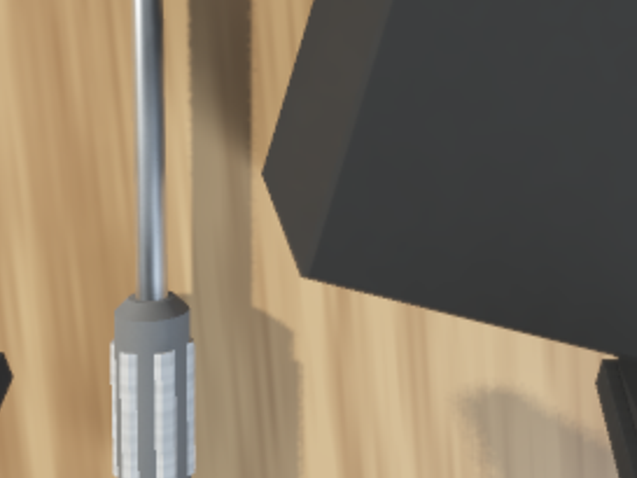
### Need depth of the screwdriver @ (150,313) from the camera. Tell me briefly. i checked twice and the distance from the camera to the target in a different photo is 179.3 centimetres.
The screwdriver @ (150,313) sits about 18 centimetres away.

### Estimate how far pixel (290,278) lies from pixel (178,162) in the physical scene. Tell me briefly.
Around 3.8 centimetres, point to point.

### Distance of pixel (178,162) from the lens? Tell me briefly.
Looks like 18.8 centimetres.

